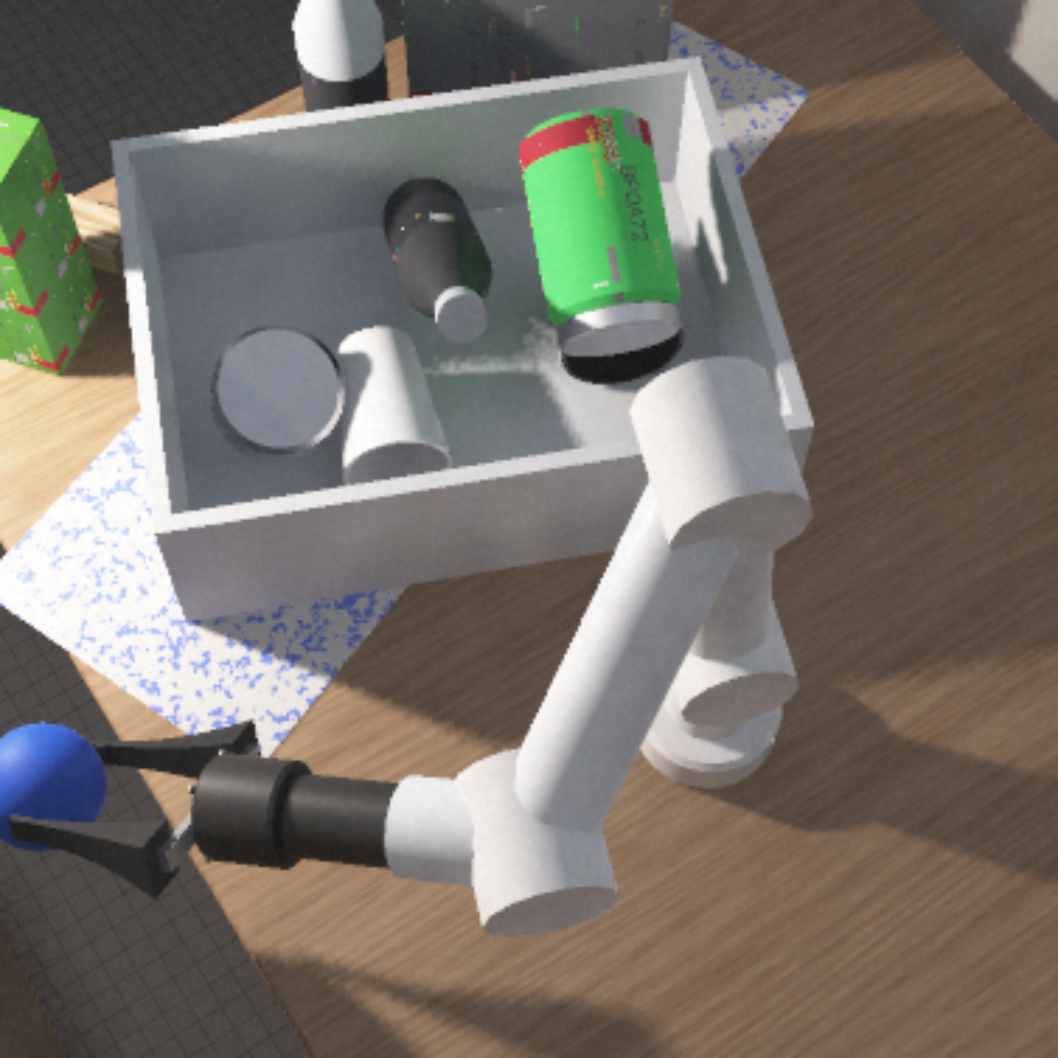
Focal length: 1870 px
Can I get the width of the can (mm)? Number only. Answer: 83
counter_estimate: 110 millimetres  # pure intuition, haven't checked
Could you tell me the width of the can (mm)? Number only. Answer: 83
